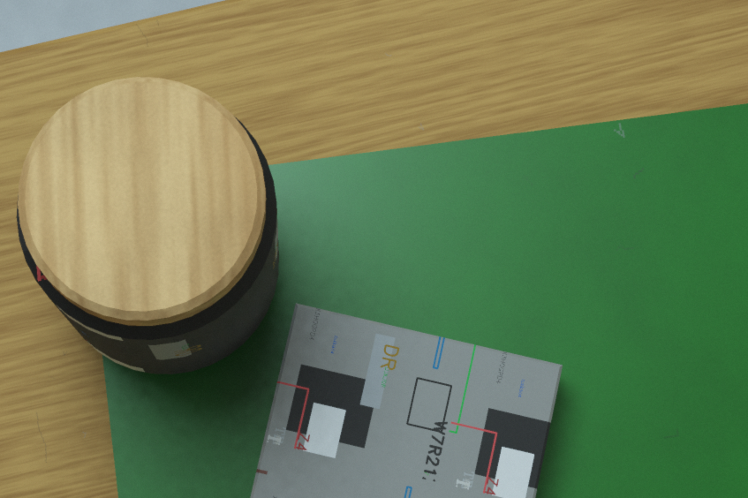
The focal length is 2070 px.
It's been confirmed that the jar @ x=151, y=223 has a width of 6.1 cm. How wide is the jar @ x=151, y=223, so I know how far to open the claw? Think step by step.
Physical span: about 6.1 cm, as given
There's nothing to calculate: the width is 6.1 cm.
